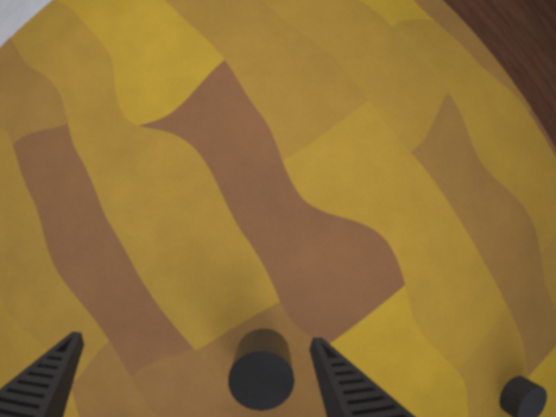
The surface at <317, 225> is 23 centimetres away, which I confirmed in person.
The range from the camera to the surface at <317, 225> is 23 centimetres.
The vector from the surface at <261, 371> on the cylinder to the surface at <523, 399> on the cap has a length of 20 centimetres.
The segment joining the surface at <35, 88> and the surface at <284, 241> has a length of 23.6 centimetres.
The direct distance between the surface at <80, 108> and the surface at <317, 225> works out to 19.4 centimetres.
